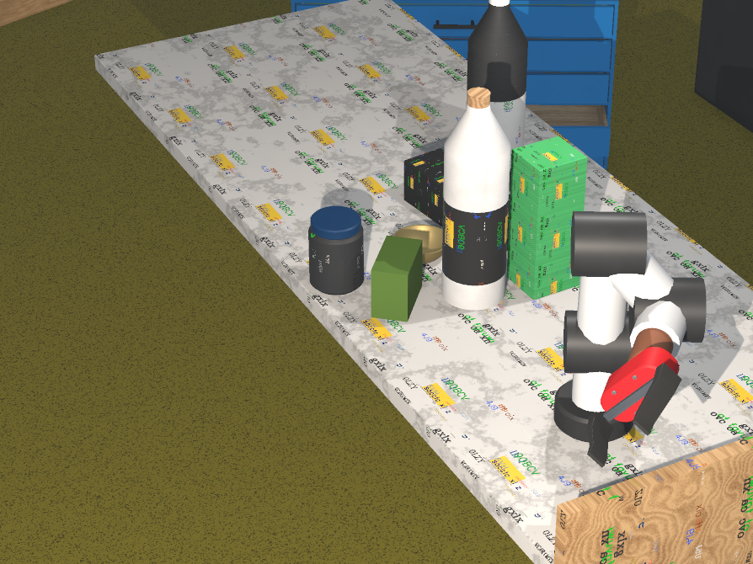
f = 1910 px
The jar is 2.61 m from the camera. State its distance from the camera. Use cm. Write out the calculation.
Depth ≈ 261.0 cm (given)
No estimate is needed, so the answer is 261.0 cm.
